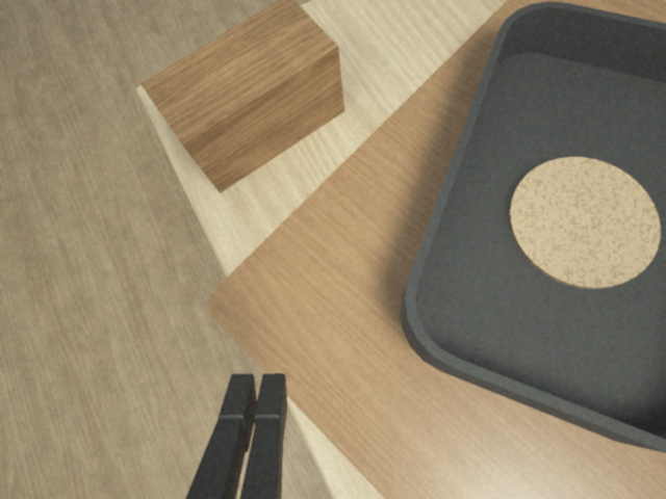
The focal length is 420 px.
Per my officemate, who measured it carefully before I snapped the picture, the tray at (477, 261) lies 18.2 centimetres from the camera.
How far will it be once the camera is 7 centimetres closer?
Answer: That comes to 11.2 centimetres.
